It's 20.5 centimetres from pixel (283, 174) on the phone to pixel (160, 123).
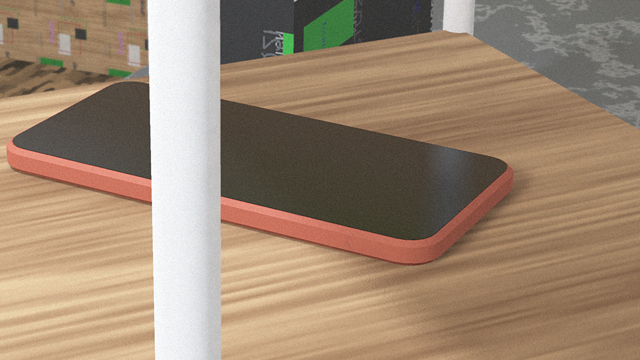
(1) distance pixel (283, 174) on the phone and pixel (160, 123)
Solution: 20.5 centimetres
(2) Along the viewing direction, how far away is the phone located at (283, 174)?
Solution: ~45.6 centimetres
